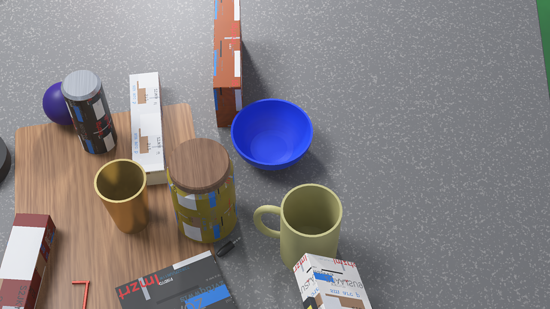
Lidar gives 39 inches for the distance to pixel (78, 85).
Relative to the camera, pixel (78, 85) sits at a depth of 39 inches.
